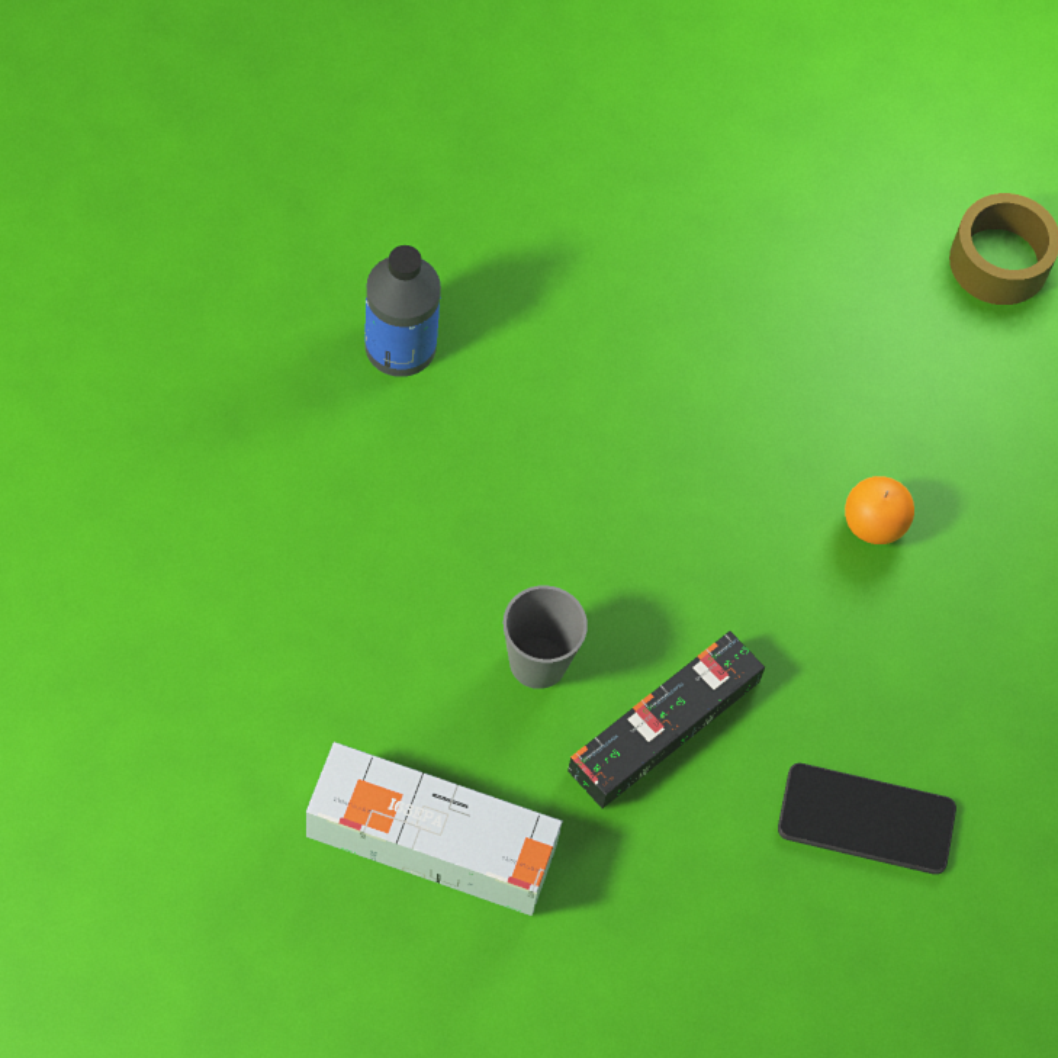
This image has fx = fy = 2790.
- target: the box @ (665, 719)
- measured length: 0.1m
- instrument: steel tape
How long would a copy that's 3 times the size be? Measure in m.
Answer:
0.3
